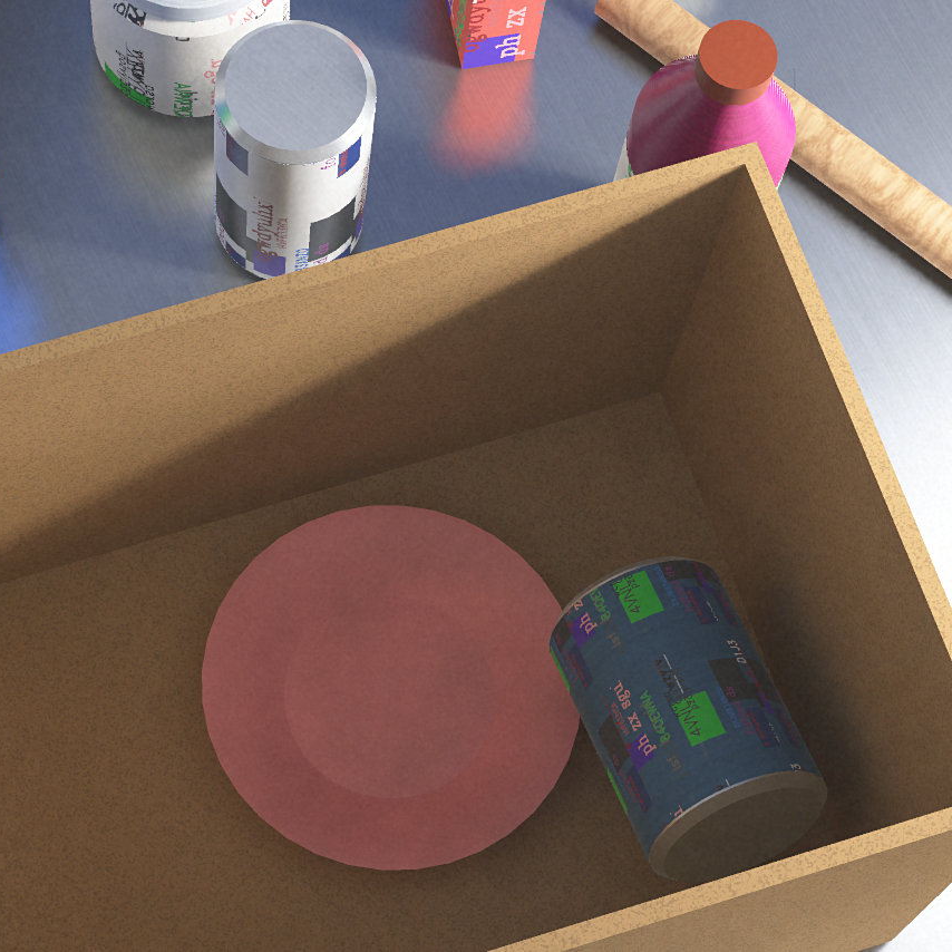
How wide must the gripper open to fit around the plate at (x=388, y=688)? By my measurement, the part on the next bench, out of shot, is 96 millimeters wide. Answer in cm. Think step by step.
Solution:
Depth ≈ 120.0 cm
Opposite edges: (206, 719), (553, 660)
Apparent size = √((553 − 206)² + (719 − 660)²) = 352 px
Focal length ≈ 2920 px
Actual size = depth × apparent size / focal length = 120.0 × 352 / 2920 = 14.5 cm
